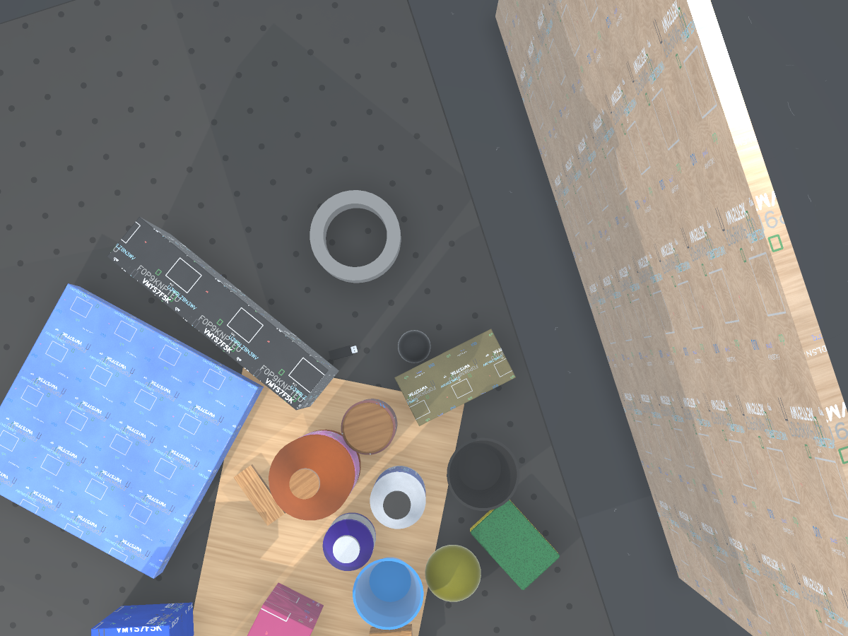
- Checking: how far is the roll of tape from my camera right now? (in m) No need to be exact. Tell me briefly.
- Somewhere near 1.8 m.
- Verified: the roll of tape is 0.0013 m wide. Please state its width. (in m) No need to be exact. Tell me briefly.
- That 0.0013 m doesn't fit this picture. I'd estimate 0.1 m.
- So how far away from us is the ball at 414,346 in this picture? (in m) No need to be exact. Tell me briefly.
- 1.8 m or so.
